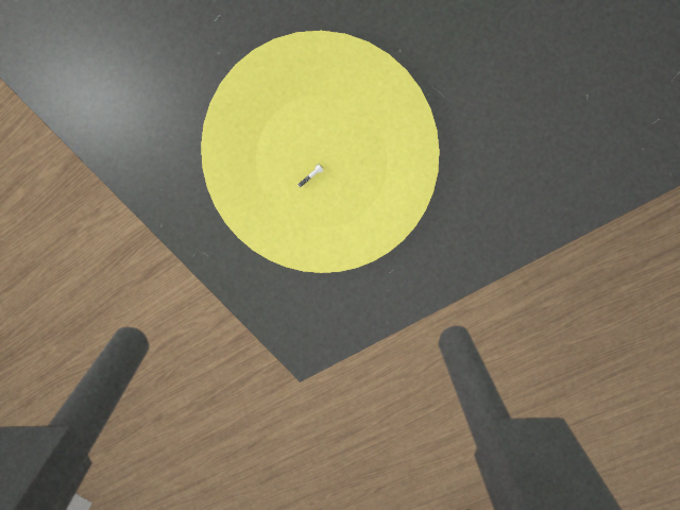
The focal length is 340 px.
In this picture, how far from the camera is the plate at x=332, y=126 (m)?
About 0.385 m.
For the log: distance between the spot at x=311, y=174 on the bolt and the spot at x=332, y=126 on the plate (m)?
Around 0.057 m, point to point.
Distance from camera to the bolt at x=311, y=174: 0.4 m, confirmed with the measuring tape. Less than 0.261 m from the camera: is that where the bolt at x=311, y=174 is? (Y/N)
N
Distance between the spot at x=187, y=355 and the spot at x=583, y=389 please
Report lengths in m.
I get 1.824 m.
